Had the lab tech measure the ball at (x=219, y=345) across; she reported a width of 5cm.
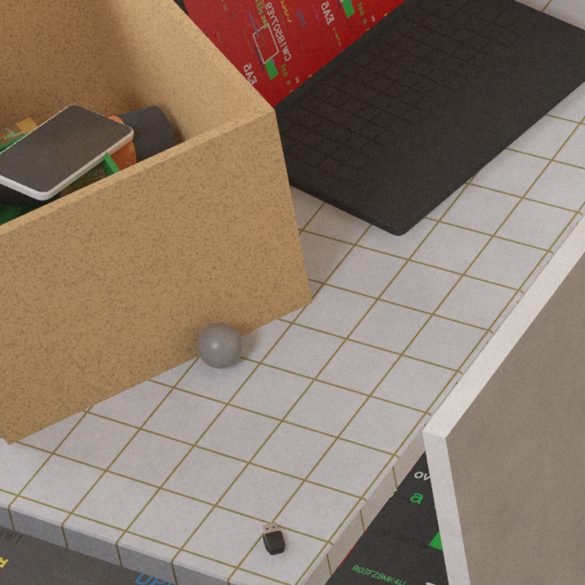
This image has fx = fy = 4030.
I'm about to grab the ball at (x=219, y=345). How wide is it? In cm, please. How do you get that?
Physical span = 5.0 cm (from the question)
No estimate is needed, so the answer is 5.0 cm.
